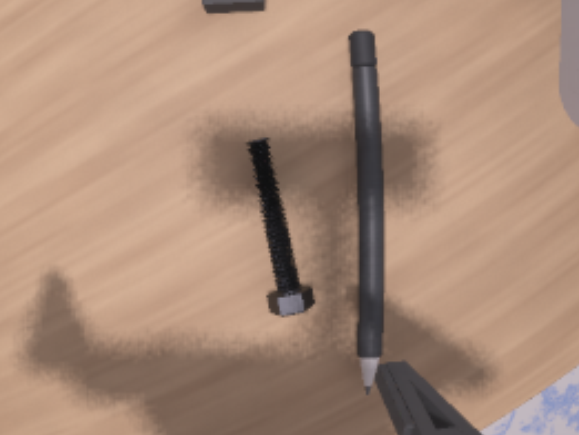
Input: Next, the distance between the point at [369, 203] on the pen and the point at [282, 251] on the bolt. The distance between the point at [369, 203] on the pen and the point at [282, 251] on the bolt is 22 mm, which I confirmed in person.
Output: 22 mm
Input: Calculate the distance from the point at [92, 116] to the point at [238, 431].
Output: I get 88 mm.
